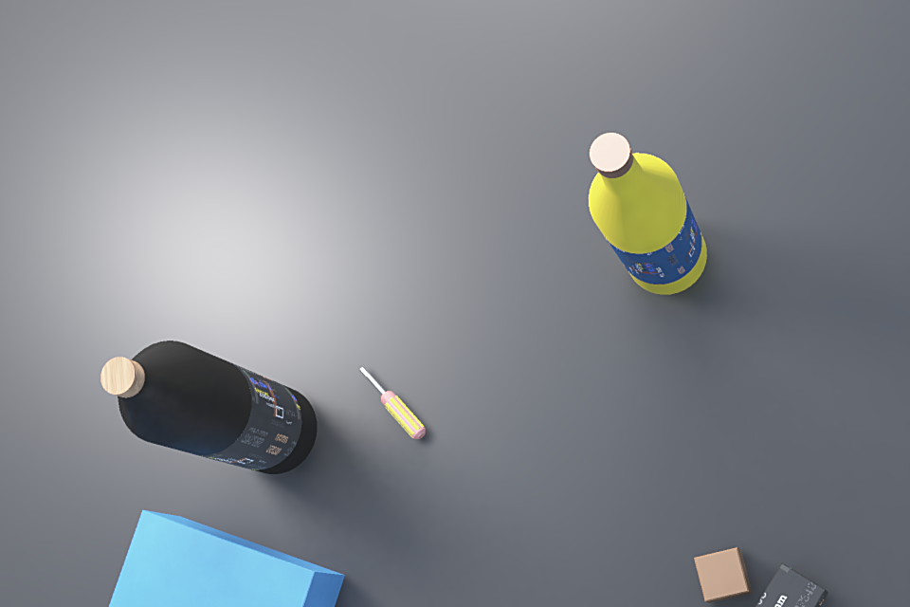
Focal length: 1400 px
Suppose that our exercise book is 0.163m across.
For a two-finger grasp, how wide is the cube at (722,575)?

Around 0.04m.

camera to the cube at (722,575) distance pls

Around 1.2m.

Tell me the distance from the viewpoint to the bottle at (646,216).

Around 1.111m.

